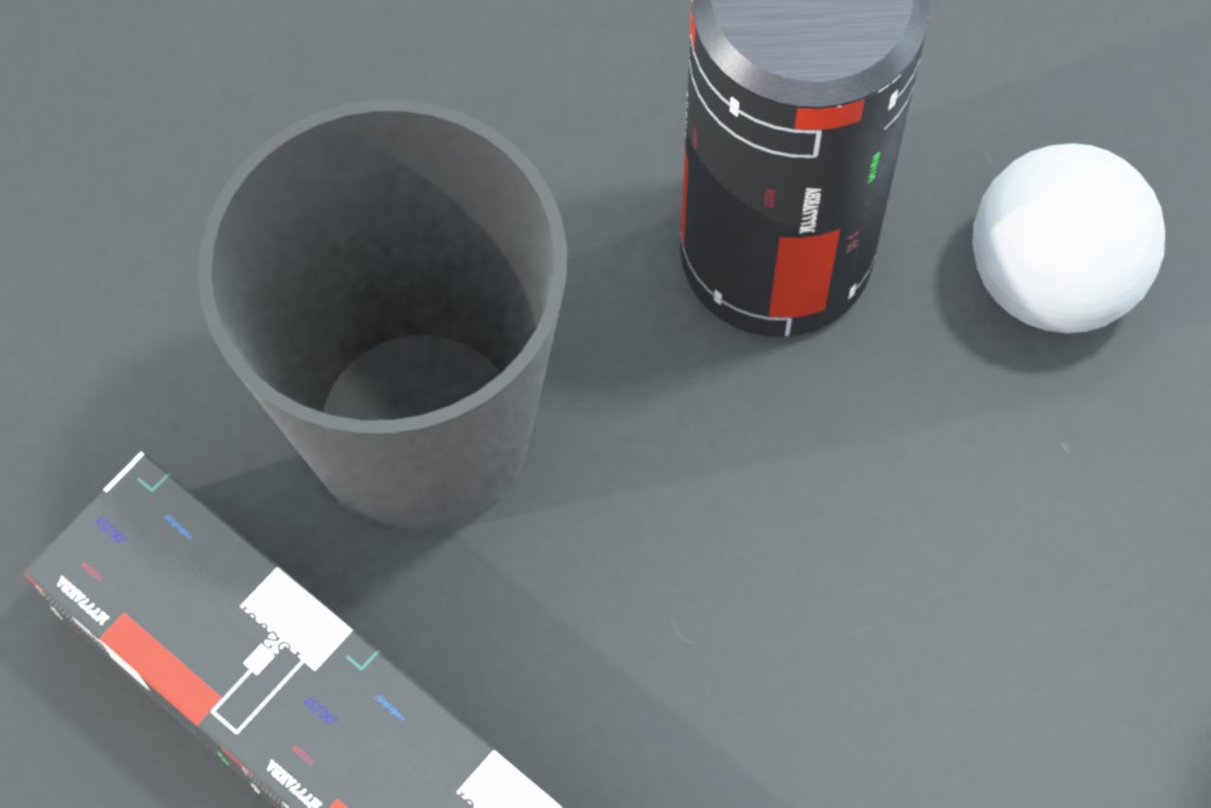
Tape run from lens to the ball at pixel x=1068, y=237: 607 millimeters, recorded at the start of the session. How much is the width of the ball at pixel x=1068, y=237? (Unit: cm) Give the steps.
Depth ~ 60.7 cm, as given
Edges: (980, 208), (1158, 267)
Span in pixels = sqrt((1158 - 980)**2 + (267 - 208)**2) = 188 px
Focal length ~ 2340 px
Actual span = depth * span in pixels / focal length = 60.7 * 188 / 2340 = 4.9 cm
